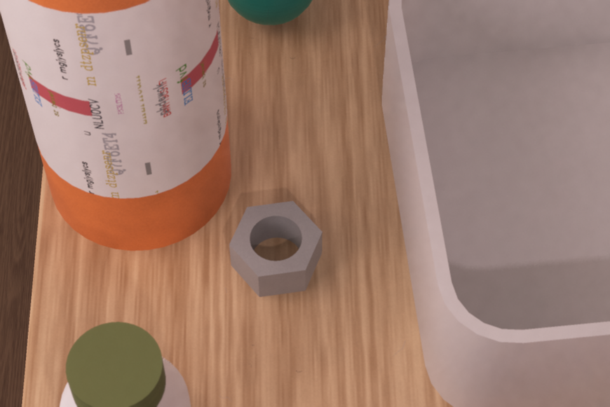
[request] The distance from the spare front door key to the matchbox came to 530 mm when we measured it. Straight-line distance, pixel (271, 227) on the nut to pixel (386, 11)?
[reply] About 129 mm apart.
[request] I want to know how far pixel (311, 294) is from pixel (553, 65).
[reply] Close to 153 mm.
